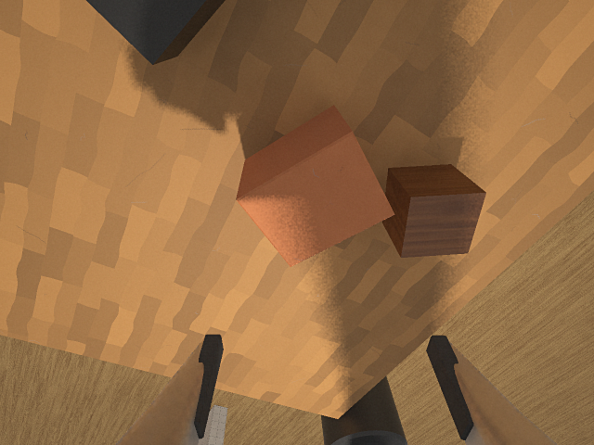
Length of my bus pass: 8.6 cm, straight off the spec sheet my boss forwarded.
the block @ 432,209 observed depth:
16.6 cm.
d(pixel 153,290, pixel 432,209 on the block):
19.5 cm.
